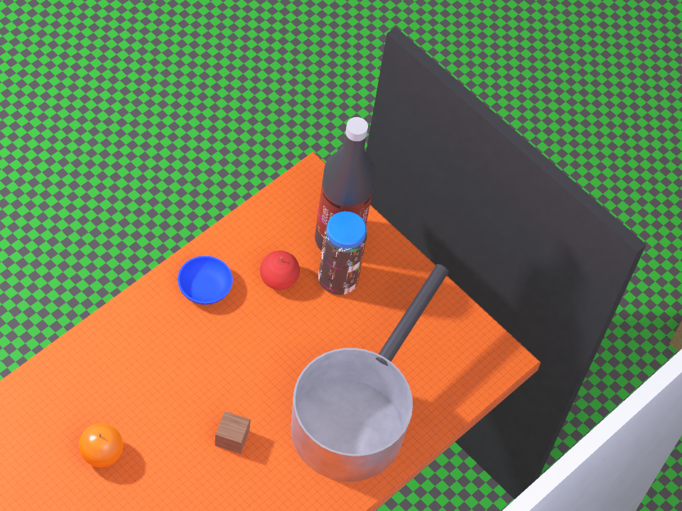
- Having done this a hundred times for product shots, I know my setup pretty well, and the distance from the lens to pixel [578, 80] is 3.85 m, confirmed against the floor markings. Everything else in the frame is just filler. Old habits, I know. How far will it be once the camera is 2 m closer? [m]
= 1.85
